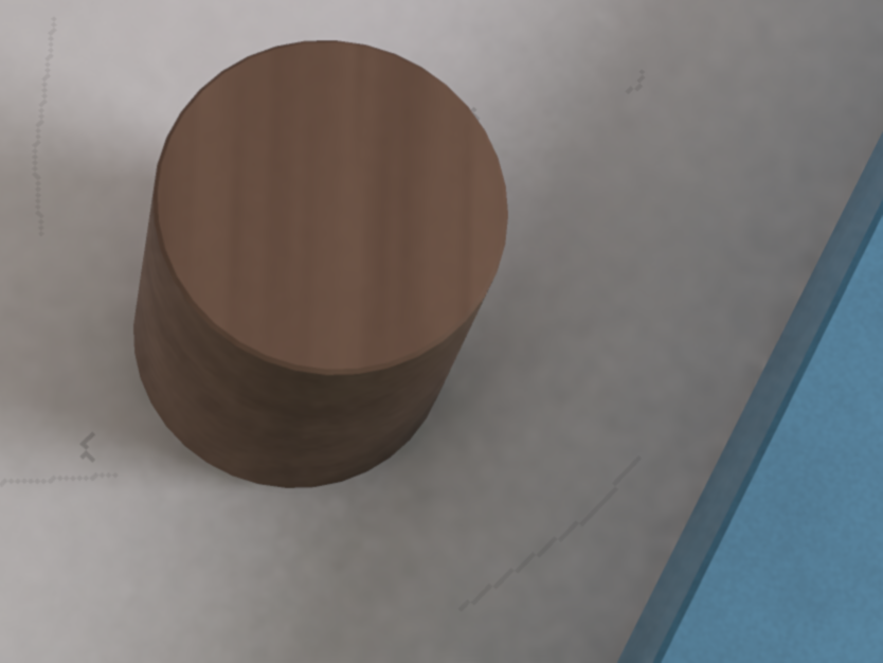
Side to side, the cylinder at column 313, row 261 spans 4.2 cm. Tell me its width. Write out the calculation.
True size ≈ 4.2 cm (as stated)
Answer: 4.2 cm
